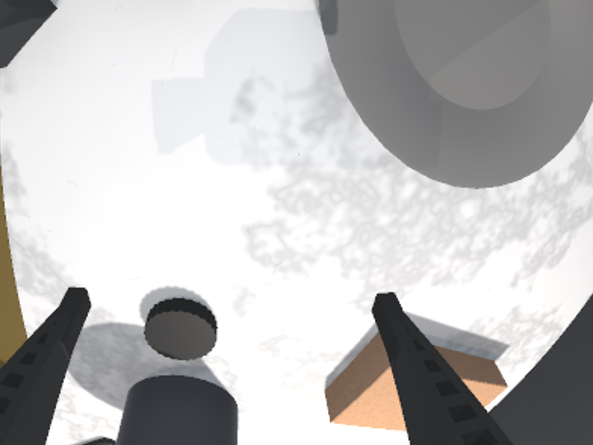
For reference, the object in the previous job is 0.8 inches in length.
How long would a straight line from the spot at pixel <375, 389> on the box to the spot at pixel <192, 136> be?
In the real scene, the spot at pixel <375, 389> on the box and the spot at pixel <192, 136> are separated by 7.6 inches, point to point.

